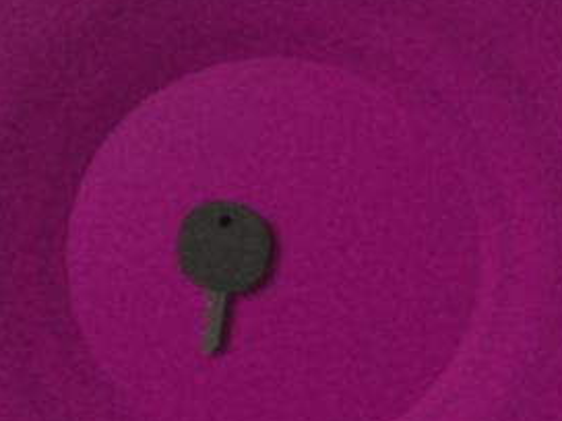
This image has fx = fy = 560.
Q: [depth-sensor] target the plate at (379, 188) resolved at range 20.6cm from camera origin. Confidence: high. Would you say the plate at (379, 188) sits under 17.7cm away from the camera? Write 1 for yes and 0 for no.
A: 0
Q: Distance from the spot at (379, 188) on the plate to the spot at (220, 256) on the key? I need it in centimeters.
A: Going straight from the spot at (220, 256) on the key to the spot at (379, 188) on the plate covers 6.3cm.
